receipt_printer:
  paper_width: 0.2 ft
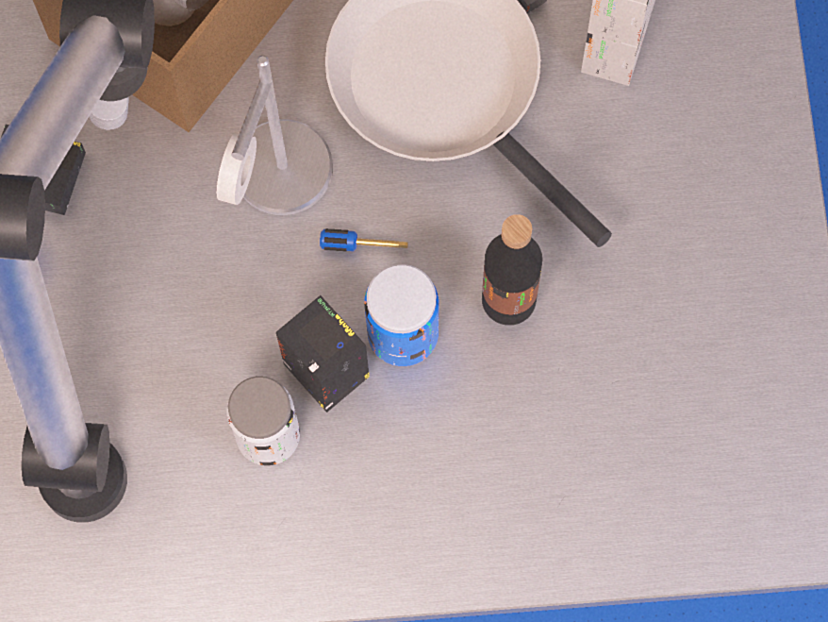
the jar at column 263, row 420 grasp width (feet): 0.2
